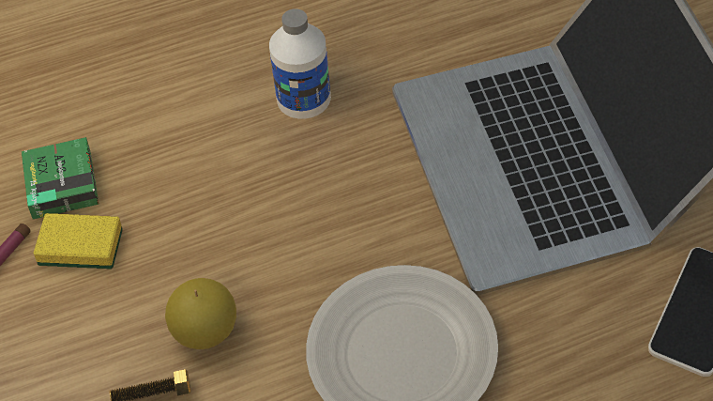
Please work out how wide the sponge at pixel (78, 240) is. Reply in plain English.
The physical width of the sponge at pixel (78, 240) comes out to 0.06 m.
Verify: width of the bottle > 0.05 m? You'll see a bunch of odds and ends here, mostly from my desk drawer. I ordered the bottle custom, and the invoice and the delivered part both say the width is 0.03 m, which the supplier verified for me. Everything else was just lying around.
no
